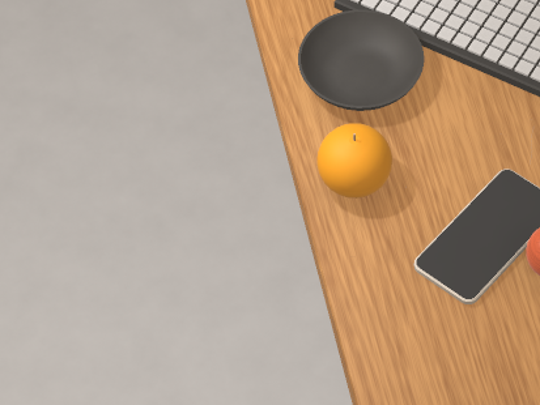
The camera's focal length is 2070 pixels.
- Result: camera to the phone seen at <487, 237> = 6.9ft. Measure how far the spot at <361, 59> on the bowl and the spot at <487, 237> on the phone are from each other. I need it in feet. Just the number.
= 0.9
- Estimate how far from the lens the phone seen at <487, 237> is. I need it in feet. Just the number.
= 6.9
